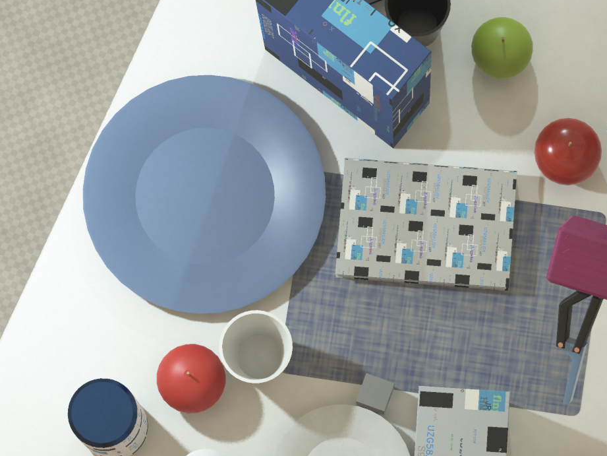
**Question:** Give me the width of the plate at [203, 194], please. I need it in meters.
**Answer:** Around 0.24 m.

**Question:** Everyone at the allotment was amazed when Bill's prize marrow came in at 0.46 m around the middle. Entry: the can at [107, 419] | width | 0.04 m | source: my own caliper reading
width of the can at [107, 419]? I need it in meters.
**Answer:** 0.04 m.

